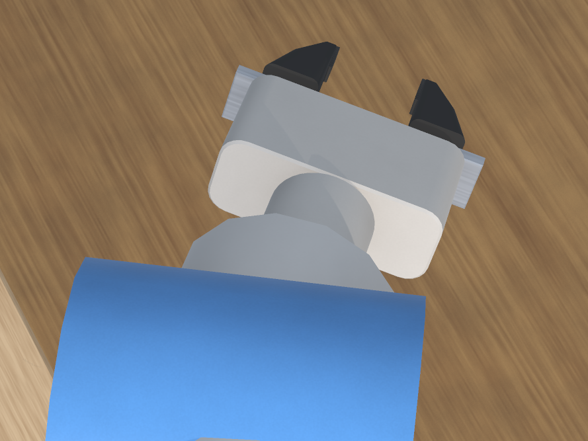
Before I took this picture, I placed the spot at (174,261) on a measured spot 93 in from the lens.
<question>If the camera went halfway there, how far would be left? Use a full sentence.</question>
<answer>It works out to 46.5 in.</answer>
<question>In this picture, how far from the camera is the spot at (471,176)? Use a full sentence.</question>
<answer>The camera depth at the spot at (471,176) is 44.9 in.</answer>
